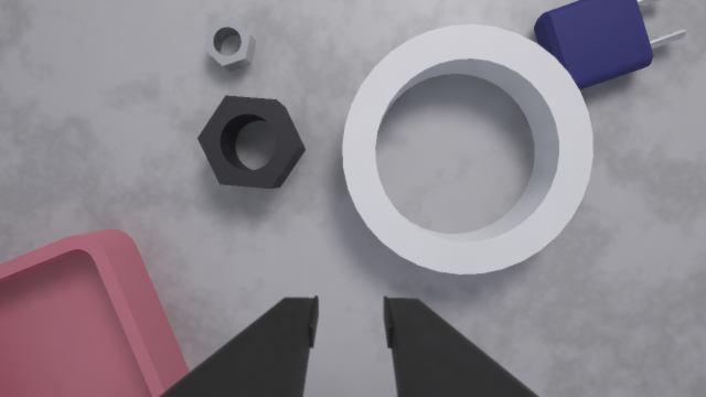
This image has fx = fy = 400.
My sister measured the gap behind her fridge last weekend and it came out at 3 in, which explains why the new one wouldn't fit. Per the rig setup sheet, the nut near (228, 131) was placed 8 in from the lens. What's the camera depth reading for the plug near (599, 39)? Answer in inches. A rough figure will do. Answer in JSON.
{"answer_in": 8}

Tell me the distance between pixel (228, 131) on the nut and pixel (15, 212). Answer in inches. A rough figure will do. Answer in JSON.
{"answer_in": 5}

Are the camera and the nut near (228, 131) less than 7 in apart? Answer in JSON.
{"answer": false}

